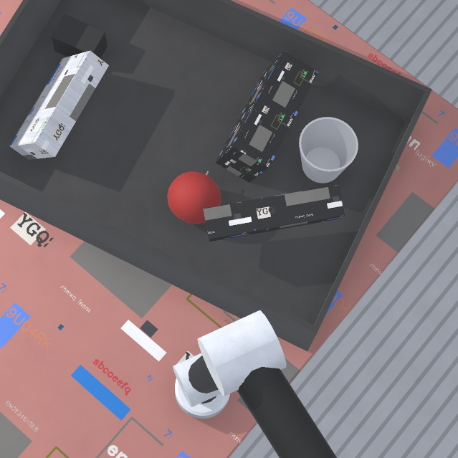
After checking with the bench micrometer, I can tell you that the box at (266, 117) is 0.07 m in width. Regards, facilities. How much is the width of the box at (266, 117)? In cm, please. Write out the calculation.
Physical size = 7.0 cm, as given
There's nothing to calculate: the width is 7.0 cm.
